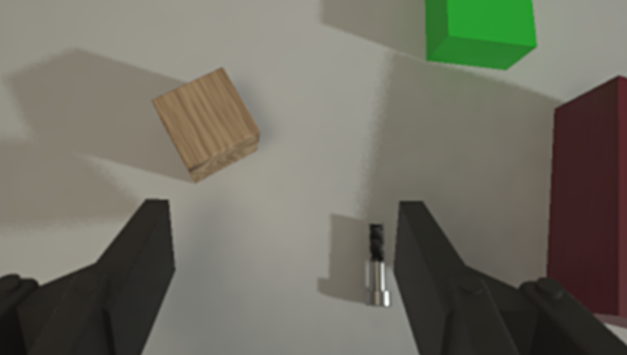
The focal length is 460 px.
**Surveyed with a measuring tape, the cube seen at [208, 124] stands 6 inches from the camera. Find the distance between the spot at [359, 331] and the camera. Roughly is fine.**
~7 inches.

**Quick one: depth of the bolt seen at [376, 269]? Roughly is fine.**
~7 inches.

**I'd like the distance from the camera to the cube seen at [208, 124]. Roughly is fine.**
6 inches.

